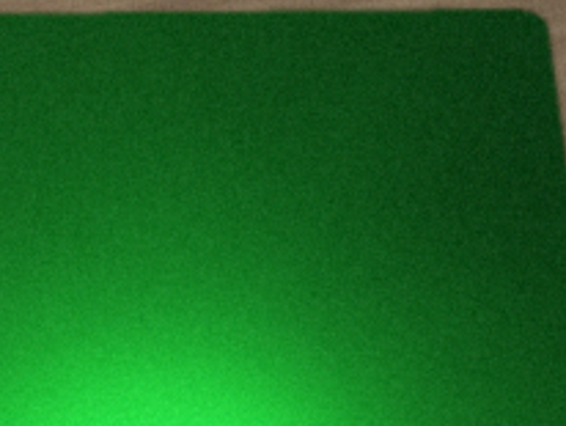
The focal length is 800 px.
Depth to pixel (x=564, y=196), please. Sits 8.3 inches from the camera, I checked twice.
8.3 inches
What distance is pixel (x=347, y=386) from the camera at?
roughly 7.2 inches
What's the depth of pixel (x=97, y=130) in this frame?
roughly 9.8 inches
